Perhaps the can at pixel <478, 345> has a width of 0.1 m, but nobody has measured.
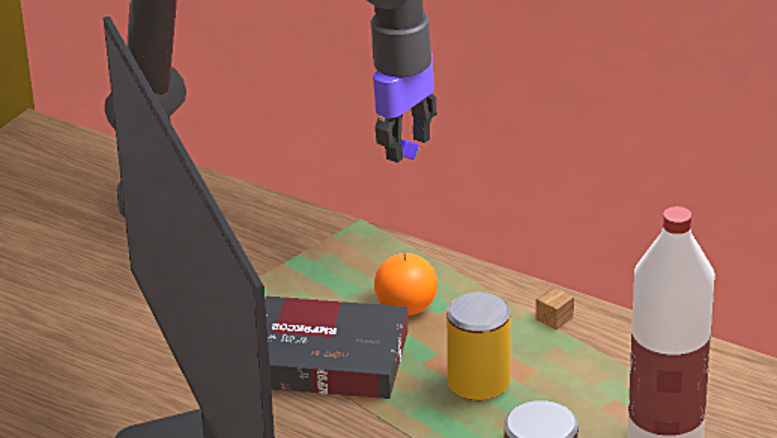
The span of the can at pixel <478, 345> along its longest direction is 0.13 m.
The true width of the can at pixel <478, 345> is 0.07 m.
